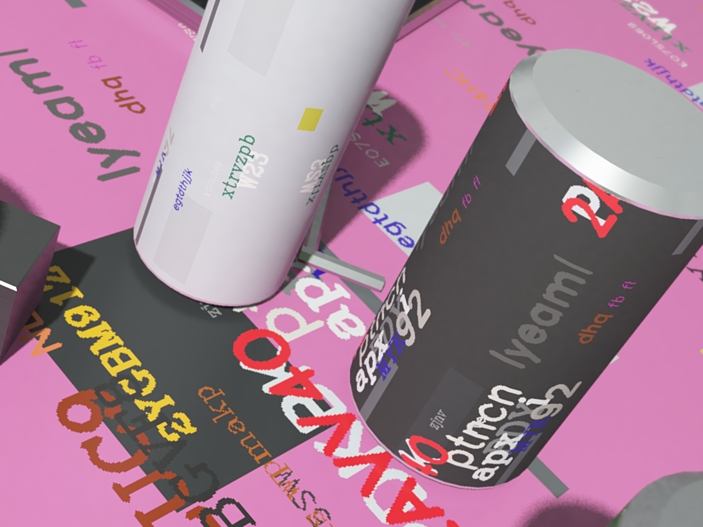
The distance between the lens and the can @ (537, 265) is 279mm.
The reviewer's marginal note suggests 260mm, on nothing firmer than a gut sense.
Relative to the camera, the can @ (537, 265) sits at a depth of 279mm.
